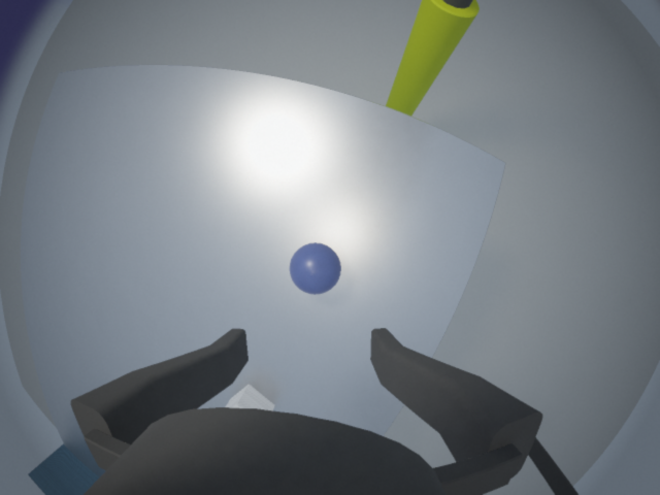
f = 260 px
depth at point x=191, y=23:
111 cm
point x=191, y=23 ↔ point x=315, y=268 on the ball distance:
196 cm
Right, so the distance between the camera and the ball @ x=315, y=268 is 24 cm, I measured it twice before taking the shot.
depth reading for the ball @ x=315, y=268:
24 cm
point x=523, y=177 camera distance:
104 cm
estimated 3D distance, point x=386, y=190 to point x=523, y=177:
123 cm
